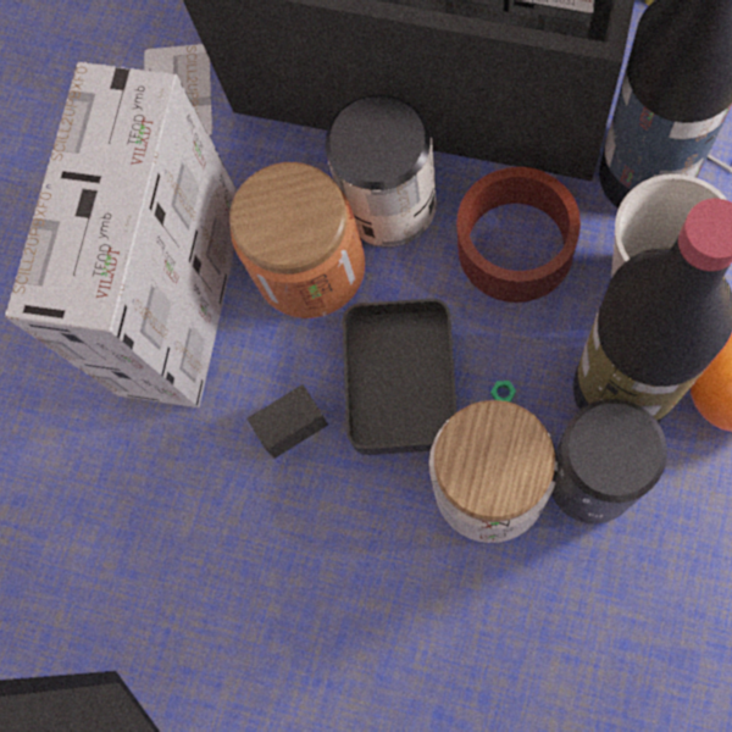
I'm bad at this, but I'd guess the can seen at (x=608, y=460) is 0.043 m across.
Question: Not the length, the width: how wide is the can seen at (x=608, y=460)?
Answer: approx. 0.063 m

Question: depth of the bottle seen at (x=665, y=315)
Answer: approx. 0.53 m

